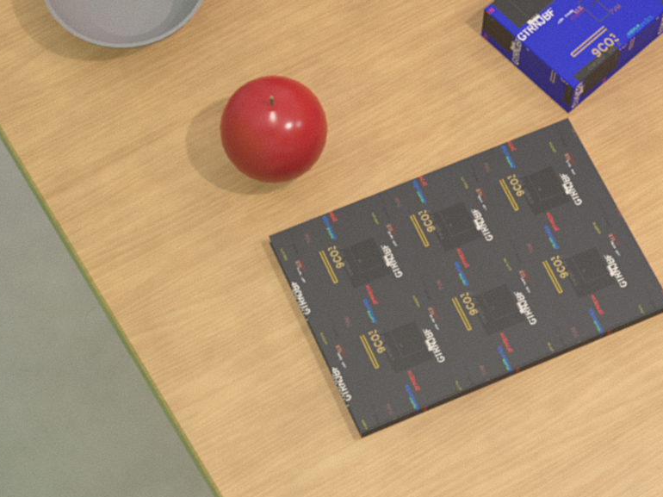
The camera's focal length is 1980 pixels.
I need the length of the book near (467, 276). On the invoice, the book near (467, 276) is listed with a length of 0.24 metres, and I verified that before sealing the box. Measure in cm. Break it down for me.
True size ≈ 24.0 cm (given)
No estimate is needed, so the answer is 24.0 cm.
